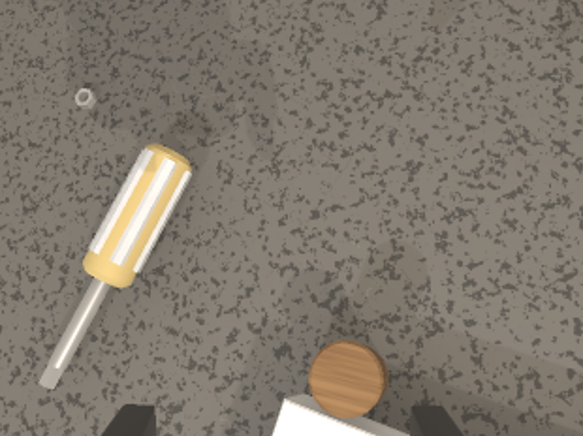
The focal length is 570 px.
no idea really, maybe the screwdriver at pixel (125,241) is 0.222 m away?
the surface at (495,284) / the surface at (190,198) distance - 0.148 m.
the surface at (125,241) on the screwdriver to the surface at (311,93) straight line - 0.116 m.
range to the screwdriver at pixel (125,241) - 0.258 m.
